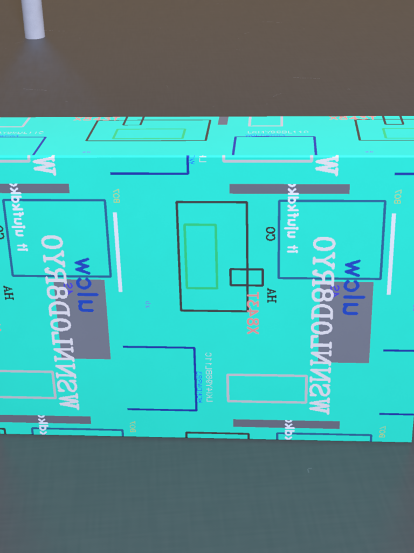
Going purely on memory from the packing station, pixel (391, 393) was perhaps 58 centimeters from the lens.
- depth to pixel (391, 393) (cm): 49.2
